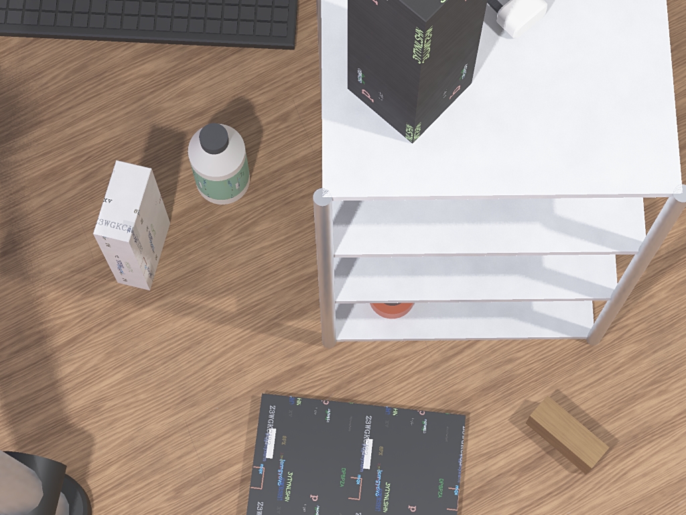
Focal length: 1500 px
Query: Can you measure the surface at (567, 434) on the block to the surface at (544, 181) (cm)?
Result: 43.7 cm
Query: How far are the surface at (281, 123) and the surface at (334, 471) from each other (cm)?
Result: 40.3 cm
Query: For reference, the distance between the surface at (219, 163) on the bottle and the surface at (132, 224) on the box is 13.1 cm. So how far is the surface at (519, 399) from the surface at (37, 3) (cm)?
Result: 67 cm
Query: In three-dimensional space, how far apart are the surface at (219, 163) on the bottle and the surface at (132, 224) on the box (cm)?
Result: 13.1 cm
